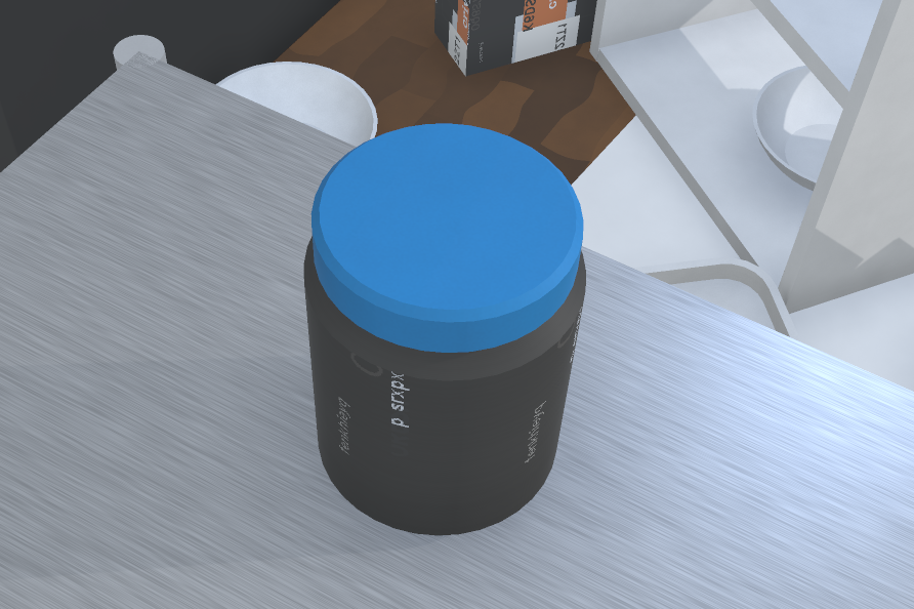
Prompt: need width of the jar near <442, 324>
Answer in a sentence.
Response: The true width of the jar near <442, 324> is 6.7 centimetres.

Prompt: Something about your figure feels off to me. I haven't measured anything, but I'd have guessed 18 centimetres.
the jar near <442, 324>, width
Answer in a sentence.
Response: The physical width of the jar near <442, 324> comes out to 6.7 centimetres.

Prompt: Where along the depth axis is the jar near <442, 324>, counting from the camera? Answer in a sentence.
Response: The camera is separated from the jar near <442, 324> by 29.2 centimetres.

